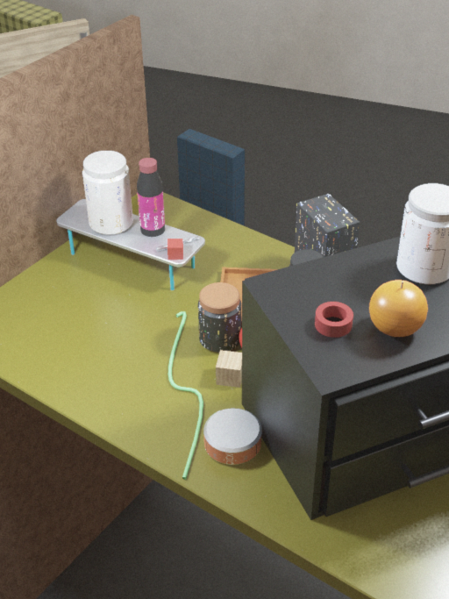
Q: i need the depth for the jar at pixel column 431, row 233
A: The camera is 114.5 centimetres from the jar at pixel column 431, row 233.
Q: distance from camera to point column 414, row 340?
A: 112 centimetres from the camera.
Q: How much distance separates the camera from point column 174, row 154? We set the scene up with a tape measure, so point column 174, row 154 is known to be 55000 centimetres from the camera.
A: That 55000 centimetres doesn't fit this picture. I'd estimate 366.2 centimetres.
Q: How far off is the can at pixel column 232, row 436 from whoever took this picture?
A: Roughly 127.8 centimetres from the viewpoint.
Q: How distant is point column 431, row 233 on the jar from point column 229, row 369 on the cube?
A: approx 40.2 centimetres
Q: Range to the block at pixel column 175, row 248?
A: 152.3 centimetres from the camera.
